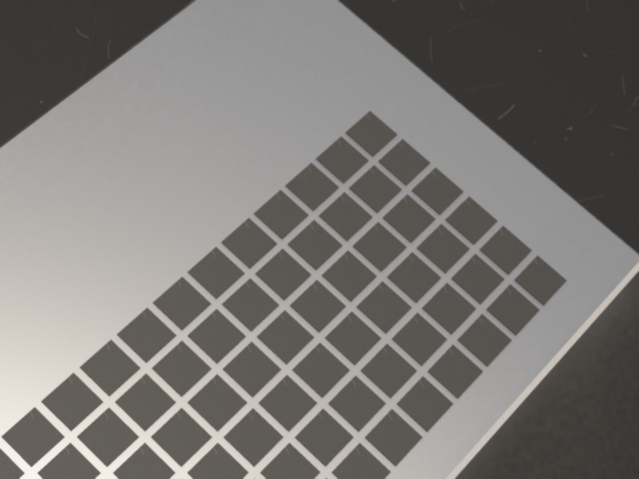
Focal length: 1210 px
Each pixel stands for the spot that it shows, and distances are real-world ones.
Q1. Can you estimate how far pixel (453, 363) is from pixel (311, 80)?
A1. 14 centimetres

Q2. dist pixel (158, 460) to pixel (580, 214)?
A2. 20.9 centimetres

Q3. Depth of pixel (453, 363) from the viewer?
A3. 48.1 centimetres

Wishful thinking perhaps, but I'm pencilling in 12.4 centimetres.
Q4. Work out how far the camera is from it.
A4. 48.1 centimetres

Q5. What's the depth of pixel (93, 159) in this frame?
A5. 49.6 centimetres

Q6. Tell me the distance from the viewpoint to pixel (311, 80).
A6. 52.9 centimetres

